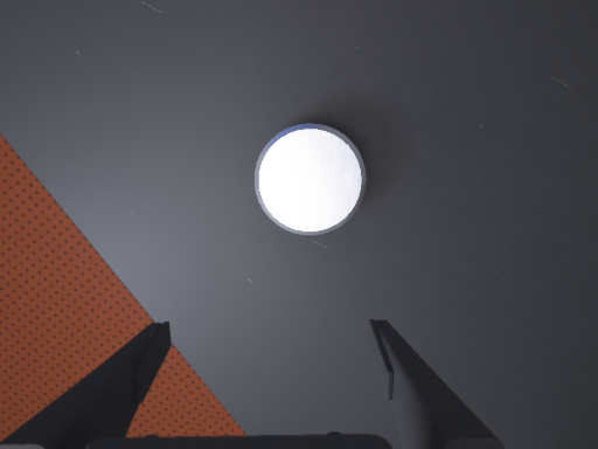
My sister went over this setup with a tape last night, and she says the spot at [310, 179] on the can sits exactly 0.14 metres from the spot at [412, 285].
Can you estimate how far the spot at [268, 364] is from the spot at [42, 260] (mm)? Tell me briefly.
1133 mm
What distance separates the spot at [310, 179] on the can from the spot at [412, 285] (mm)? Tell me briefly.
140 mm, as you mentioned.
